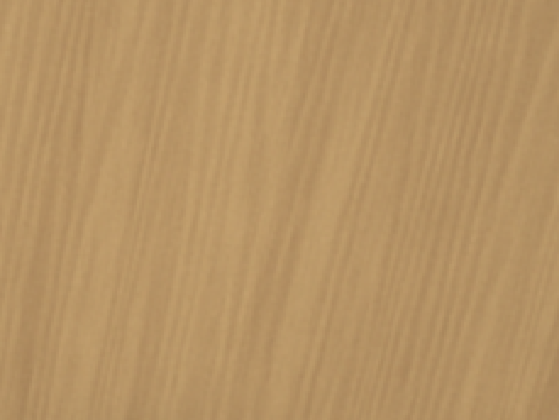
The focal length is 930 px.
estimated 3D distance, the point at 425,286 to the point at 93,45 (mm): 82
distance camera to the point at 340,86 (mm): 186
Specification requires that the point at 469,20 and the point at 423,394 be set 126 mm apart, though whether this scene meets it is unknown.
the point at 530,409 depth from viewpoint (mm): 198
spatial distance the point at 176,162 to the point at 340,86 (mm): 35
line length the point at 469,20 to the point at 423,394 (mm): 75
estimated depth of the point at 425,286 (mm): 192
